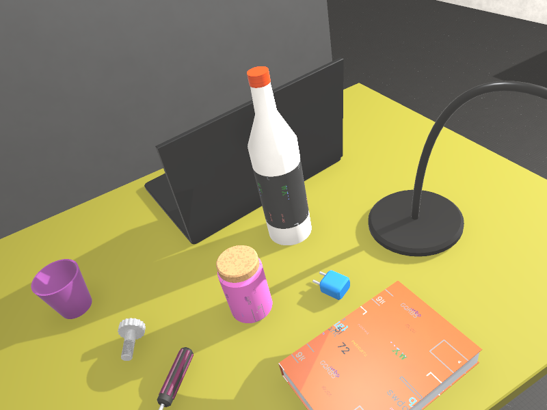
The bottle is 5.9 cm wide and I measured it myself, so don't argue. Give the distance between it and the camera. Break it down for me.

Real size = 5.9 cm (as stated)
Opposite edges: (251, 161), (298, 150)
Size in the image = sqrt((298 - 251)^2 + (161 - 150)^2) = 48 px
Focal length ≈ 460 px
Distance from the camera = focal length * real size / size in the image = 460 * 5.9 / 48 = 56.5 cm
